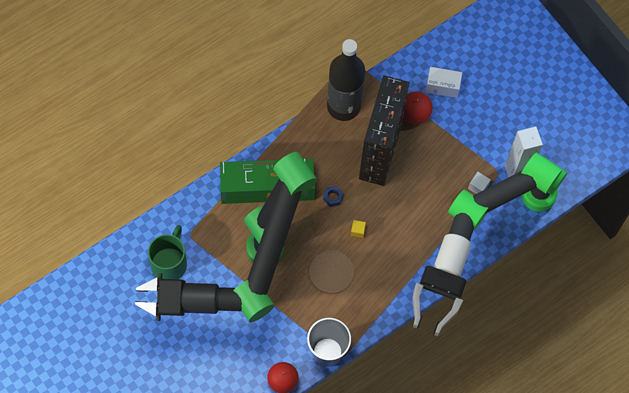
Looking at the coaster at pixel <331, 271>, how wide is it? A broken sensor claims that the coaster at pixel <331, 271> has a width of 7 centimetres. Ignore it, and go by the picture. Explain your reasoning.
Distance: about 337.7 cm
Edge pixels: (309, 272), (353, 272)
Size in pixels = 353 - 309 = 44 px
Focal length: about 1570 px
Physical size = distance * size in pixels / focal length = 337.7 * 44 / 1570 = 9.5 cm
